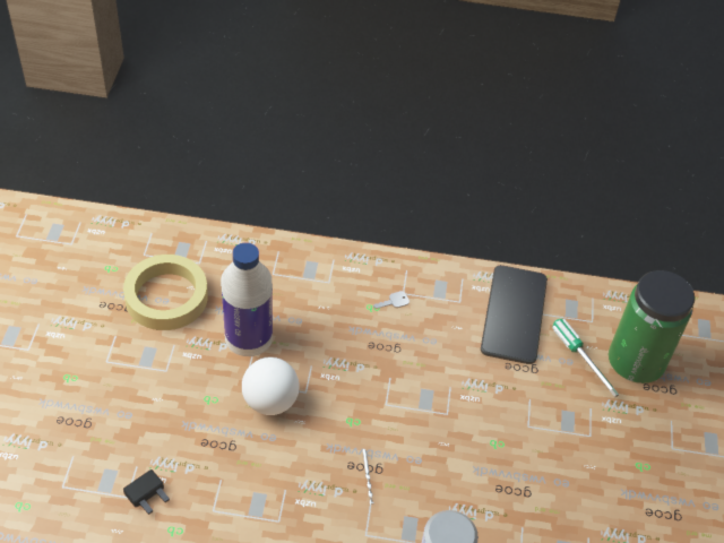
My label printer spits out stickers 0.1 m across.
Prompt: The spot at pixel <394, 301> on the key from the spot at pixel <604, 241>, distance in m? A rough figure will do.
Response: ~1.1 m

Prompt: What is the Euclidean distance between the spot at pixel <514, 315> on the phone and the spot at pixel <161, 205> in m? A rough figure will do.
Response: ~1.2 m

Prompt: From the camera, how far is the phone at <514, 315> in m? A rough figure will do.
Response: ~1.4 m

